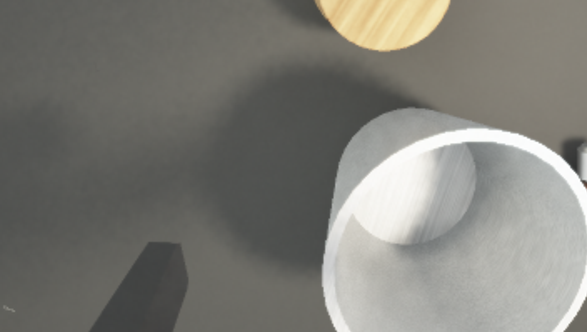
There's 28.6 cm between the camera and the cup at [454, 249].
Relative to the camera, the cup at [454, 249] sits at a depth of 28.6 cm.
